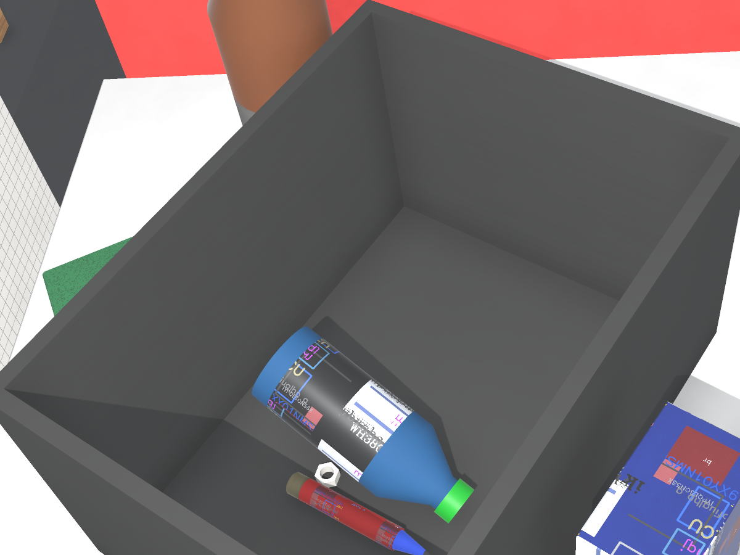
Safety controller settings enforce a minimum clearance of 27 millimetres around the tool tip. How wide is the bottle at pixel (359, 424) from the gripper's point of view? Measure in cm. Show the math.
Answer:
Distance ≈ 79.0 cm
Edges: (339, 466), (395, 396)
Size in pixels = √((395 − 339)² + (466 − 396)²) = 90 px
Focal length ≈ 1110 px
Physical size = distance × size in pixels ÷ focal length = 79.0 × 90 ÷ 1110 = 6.4 cm
